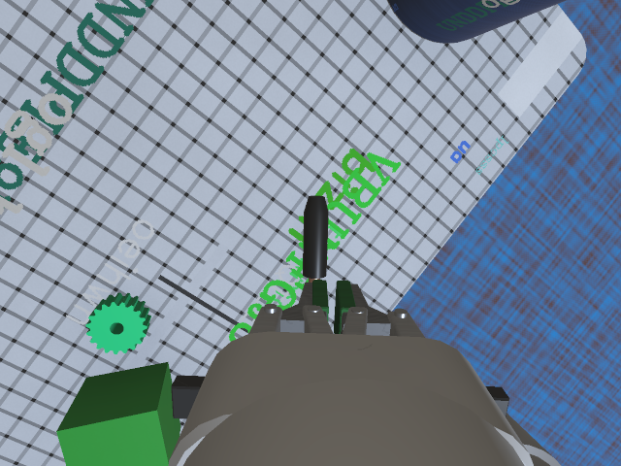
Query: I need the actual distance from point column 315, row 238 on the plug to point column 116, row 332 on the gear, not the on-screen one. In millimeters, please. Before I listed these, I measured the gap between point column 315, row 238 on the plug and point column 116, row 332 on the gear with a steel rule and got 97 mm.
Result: 97 mm.
